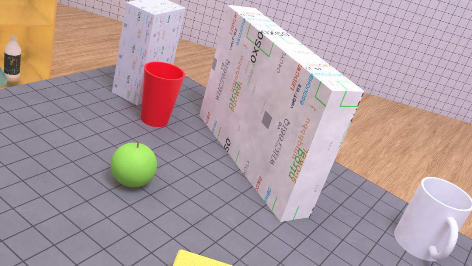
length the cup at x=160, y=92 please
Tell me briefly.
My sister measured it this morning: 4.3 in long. 4.3 in.
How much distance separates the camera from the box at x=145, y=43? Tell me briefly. The camera is 32.4 in from the box at x=145, y=43.
